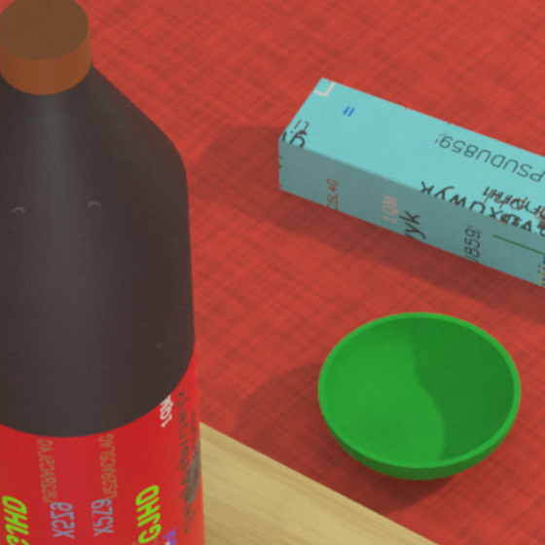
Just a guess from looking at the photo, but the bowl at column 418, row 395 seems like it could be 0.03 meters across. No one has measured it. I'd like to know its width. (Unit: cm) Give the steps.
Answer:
Depth: about 198.0 cm
Opposite edges: (318, 396), (520, 396)
Size in the image = 520 - 318 = 202 px
Focal length: about 4170 px
Actual size = depth * size in the image / focal length = 198.0 * 202 / 4170 = 9.6 cm
